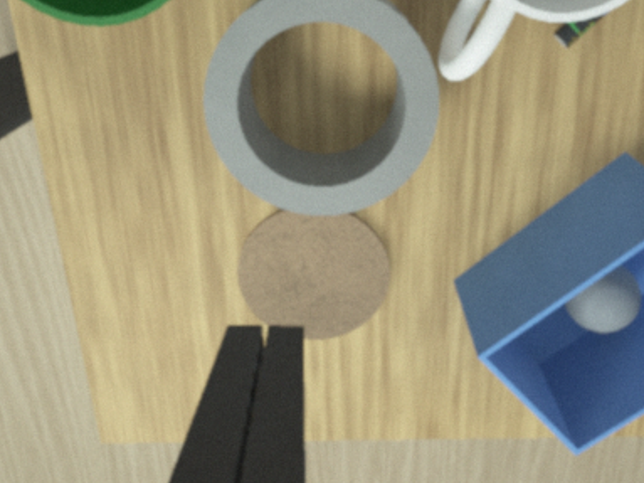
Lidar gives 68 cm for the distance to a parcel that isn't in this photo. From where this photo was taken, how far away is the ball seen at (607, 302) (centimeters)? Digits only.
34
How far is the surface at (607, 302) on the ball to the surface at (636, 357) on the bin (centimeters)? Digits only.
4
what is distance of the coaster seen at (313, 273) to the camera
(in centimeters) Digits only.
38
